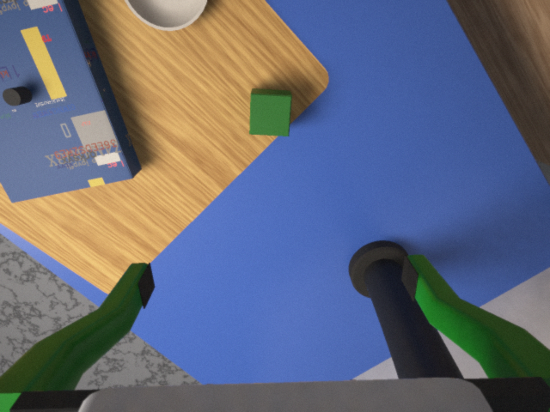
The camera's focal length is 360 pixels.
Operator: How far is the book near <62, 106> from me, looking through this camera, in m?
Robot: about 0.397 meters
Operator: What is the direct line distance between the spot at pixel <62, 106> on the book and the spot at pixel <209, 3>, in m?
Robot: about 0.195 meters
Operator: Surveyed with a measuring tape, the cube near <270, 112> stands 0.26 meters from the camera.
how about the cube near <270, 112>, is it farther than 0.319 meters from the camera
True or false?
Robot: false
